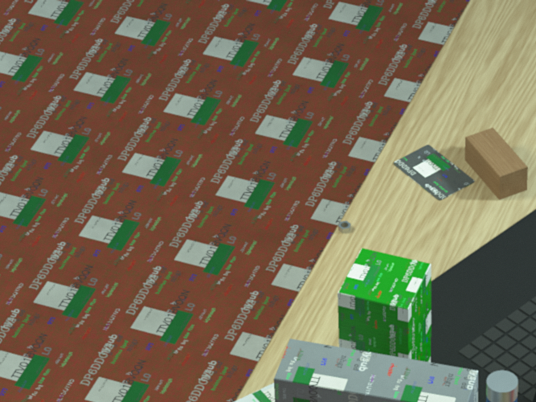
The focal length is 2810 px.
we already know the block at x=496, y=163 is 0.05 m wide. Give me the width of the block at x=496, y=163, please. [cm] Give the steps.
Real size ≈ 5.0 cm (as stated)
No estimate is needed, so the answer is 5.0 cm.
